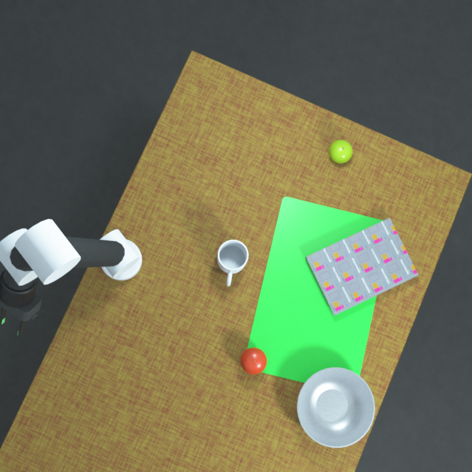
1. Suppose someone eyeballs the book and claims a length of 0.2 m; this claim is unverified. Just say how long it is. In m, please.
0.24 m.
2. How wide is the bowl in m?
0.19 m.
